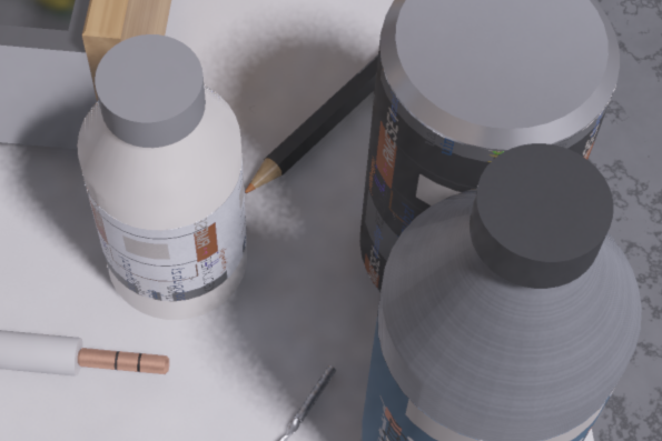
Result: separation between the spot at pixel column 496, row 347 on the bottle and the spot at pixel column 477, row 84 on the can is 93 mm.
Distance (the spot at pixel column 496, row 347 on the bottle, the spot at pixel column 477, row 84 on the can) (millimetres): 93
